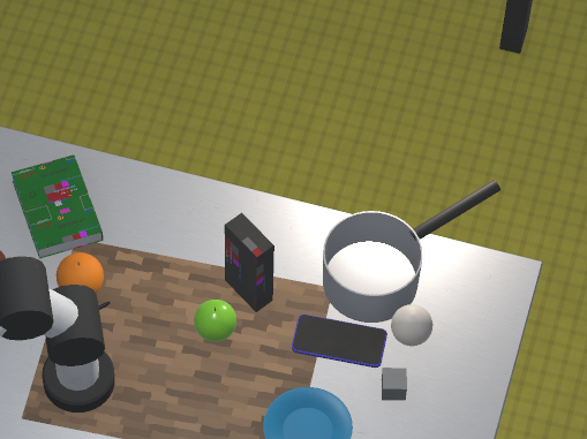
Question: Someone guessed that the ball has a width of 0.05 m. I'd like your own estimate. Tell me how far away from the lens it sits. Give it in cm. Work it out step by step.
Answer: Actual span ~ 6.8 cm
Endpoints: (391, 324), (431, 324)
Span in pixels = 431 - 391 = 40 px
Focal length ~ 2430 px
Distance = focal length * actual span / span in pixels = 2430 * 6.8 / 40 = 413.1 cm
